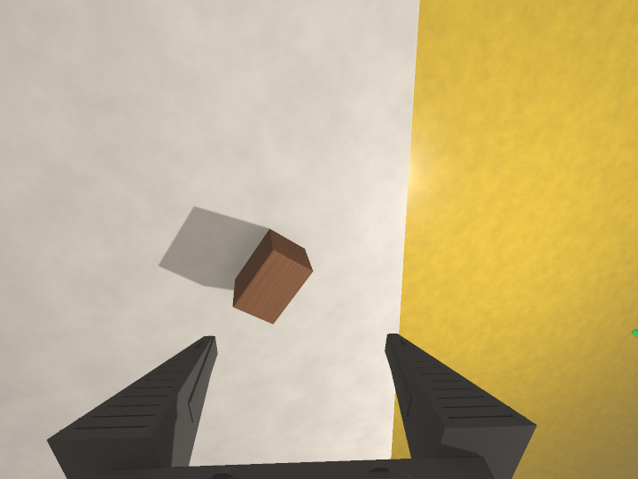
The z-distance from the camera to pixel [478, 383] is 1903mm.
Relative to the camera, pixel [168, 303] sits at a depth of 411mm.
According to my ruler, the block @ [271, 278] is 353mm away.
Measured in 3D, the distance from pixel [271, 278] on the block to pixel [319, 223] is 102mm.
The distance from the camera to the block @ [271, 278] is 353mm.
